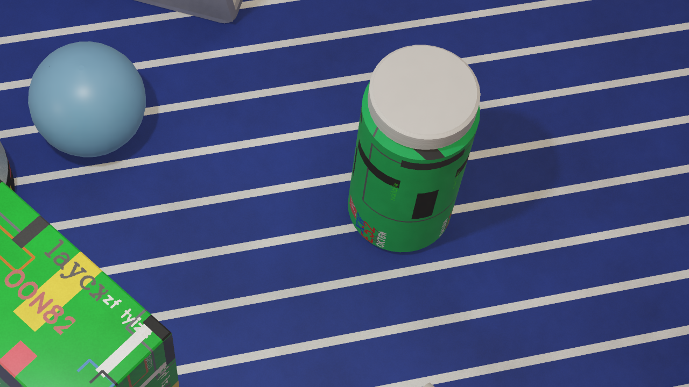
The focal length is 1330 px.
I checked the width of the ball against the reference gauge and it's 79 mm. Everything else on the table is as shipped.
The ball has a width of 79 mm.
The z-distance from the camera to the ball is 893 mm.
